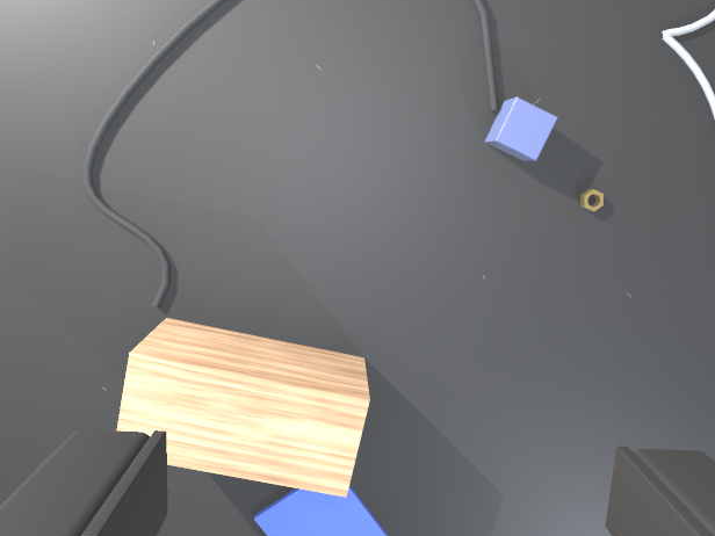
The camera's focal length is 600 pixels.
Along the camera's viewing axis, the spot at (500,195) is 395 mm out.
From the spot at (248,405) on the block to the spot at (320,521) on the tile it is 143 mm.
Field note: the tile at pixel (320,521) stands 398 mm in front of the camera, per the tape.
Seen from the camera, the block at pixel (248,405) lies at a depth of 314 mm.
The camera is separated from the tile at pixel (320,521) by 398 mm.
